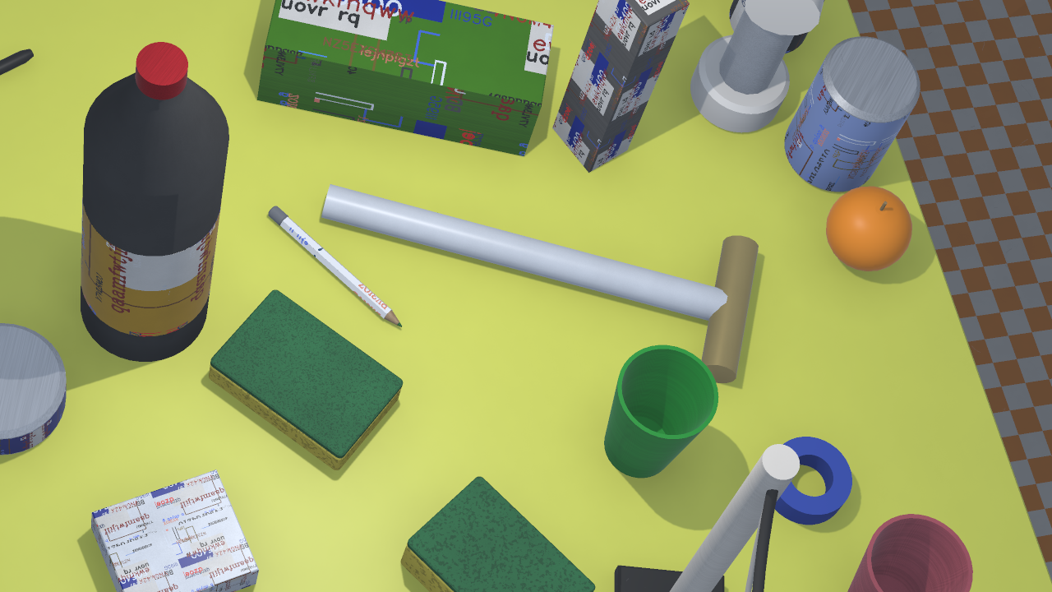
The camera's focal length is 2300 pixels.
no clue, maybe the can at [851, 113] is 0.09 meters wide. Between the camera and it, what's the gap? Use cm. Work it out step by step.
True size ≈ 7.3 cm
Endpoints: (808, 88), (894, 140)
Size in the image = √((894 - 808)² + (140 - 88)²) = 100 px
Distance from the camera = focal length × true size / size in the image = 2300 × 7.3 / 100 = 167.9 cm
